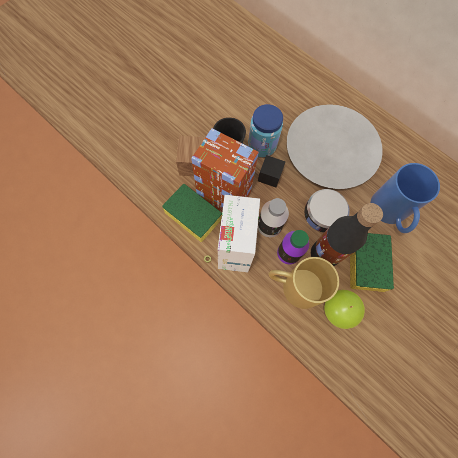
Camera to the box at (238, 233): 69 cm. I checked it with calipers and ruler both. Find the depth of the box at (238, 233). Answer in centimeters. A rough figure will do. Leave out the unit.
69
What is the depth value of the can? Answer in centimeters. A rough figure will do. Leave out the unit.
86
